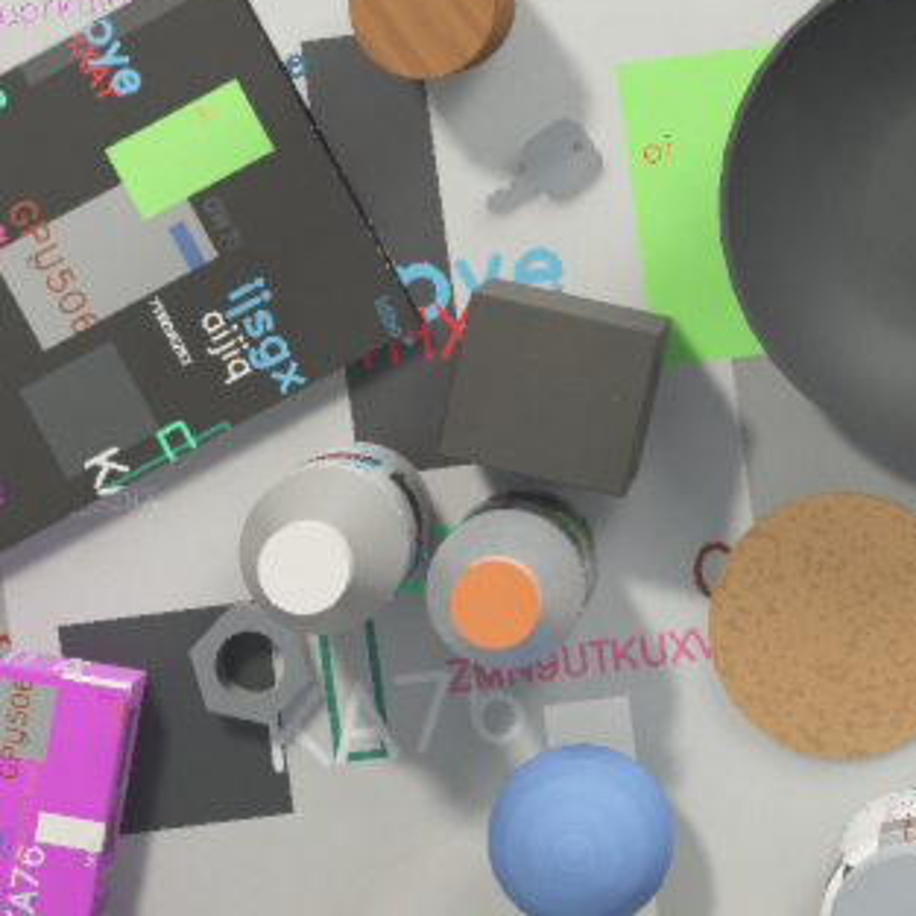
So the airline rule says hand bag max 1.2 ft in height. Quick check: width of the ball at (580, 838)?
0.2 ft or so.
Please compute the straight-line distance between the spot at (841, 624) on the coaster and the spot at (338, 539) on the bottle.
Around 0.7 ft, point to point.
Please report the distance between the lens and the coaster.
Looks like 6.2 ft.
